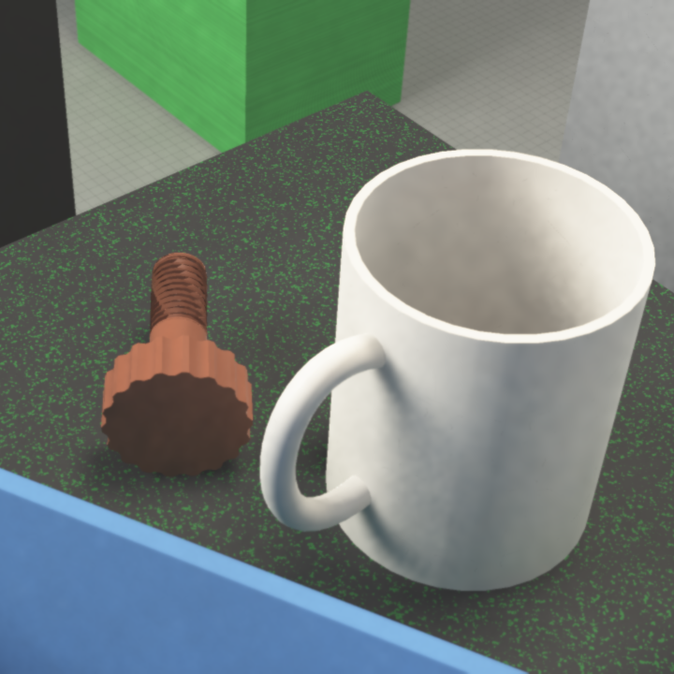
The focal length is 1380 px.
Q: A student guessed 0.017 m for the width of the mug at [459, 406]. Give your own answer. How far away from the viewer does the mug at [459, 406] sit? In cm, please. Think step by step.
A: Physical span ≈ 8.5 cm
Edge pixels: (337, 316), (613, 419)
Span in pixels = √((613 - 337)² + (419 - 316)²) = 295 px
Distance = focal length × physical span / span in pixels = 1380 × 8.5 / 295 = 39.8 cm
